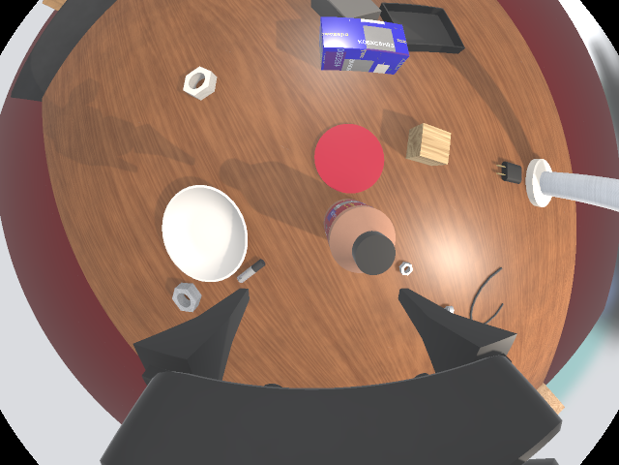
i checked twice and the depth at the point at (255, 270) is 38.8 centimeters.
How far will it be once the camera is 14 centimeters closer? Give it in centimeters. 24.8
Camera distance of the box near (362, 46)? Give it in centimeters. 24.2
